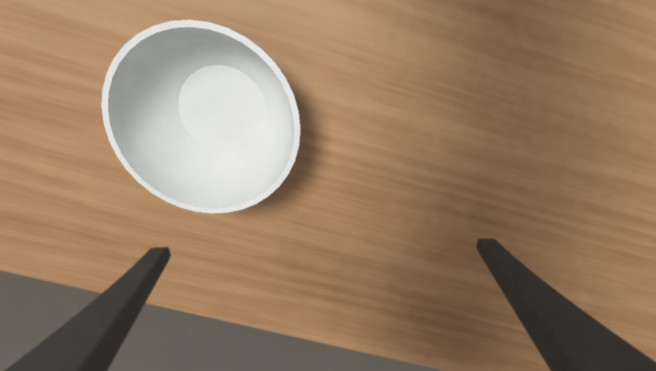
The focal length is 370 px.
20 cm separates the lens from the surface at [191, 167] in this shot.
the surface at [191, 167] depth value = 20 cm
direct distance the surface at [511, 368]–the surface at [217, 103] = 28 cm
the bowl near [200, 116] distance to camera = 20 cm
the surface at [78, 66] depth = 19 cm
